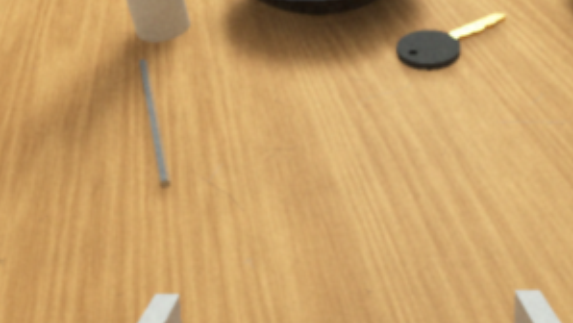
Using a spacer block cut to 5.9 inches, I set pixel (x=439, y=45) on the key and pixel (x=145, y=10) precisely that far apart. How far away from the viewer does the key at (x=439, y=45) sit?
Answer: 11.5 inches
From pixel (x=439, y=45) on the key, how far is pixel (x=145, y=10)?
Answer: 5.9 inches
